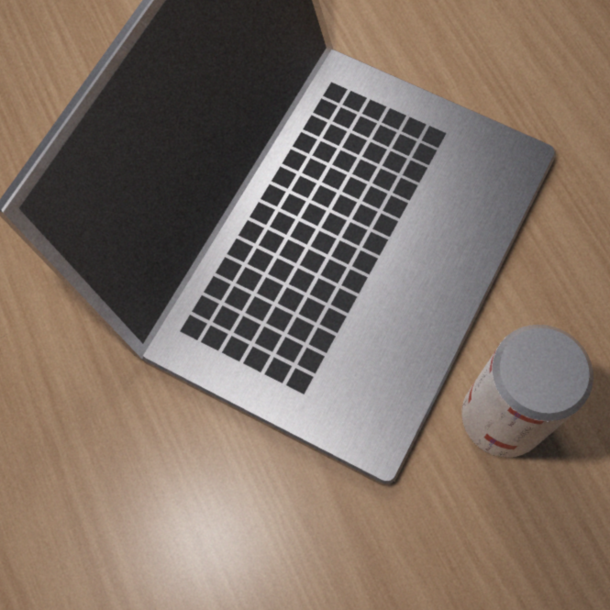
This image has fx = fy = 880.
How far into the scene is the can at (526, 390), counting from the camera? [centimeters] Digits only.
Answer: 56.8
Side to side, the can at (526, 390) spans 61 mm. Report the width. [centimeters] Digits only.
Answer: 6.1
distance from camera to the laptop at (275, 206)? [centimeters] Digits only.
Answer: 73.1
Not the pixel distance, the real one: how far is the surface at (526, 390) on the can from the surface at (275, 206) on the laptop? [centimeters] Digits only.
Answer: 27.5
